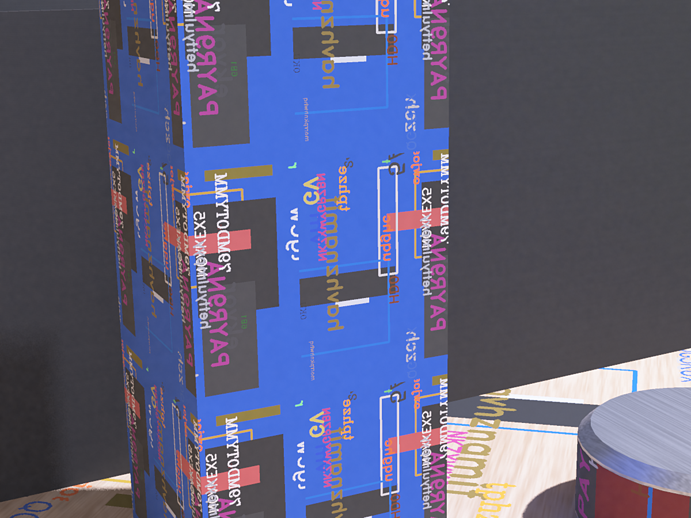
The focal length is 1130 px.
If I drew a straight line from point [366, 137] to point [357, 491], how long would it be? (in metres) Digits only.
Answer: 0.1
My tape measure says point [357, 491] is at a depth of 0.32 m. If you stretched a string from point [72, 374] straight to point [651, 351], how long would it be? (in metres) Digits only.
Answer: 0.28
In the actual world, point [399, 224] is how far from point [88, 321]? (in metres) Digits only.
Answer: 0.15
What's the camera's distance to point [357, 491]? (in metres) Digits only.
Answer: 0.32
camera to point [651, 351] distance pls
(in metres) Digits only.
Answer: 0.54
